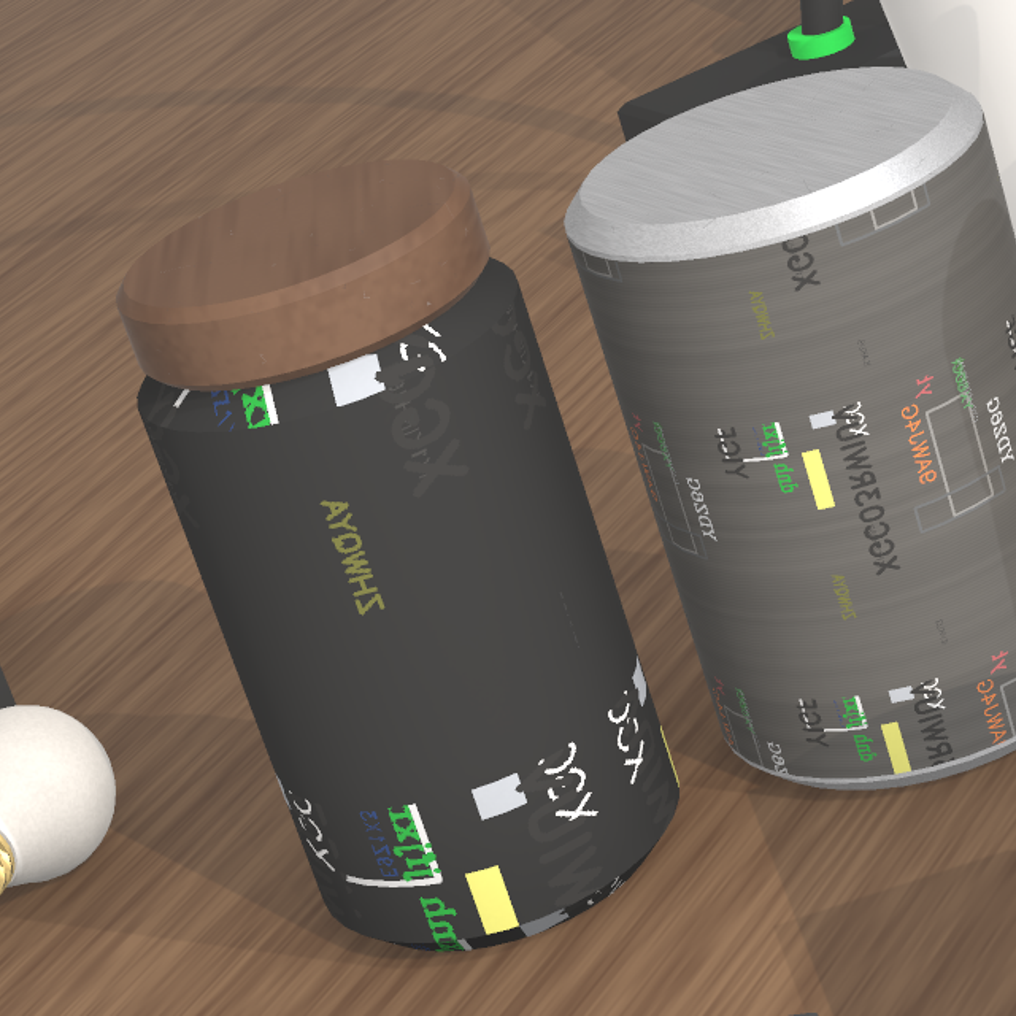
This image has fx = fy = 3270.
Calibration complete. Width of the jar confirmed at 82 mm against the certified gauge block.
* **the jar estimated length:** 170 mm.
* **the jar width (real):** 82 mm.
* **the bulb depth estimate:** 768 mm.
